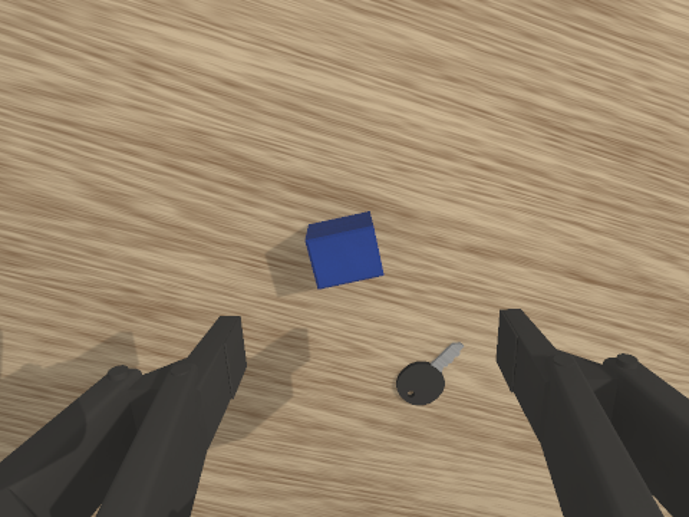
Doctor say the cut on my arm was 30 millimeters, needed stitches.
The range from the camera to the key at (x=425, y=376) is 256 millimeters.
